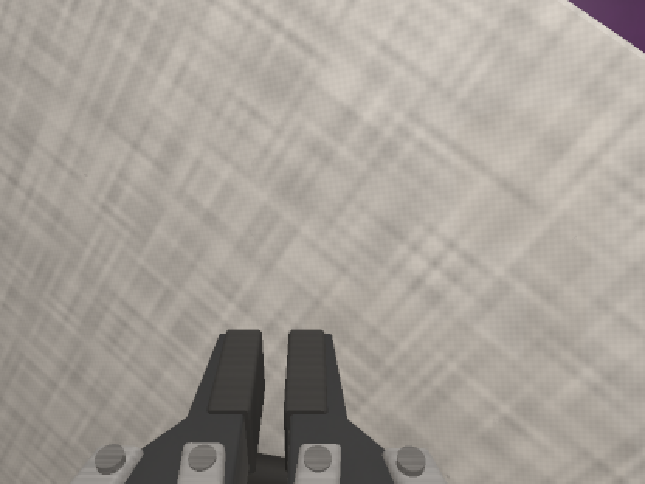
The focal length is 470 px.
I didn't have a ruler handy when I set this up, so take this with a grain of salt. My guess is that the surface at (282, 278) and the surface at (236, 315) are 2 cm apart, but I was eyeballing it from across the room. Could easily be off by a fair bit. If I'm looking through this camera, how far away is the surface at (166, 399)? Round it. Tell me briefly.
Approximately 21 cm.
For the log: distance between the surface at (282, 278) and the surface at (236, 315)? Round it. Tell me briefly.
About 3 cm apart.
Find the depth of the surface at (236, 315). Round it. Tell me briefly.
Roughly 19 cm.
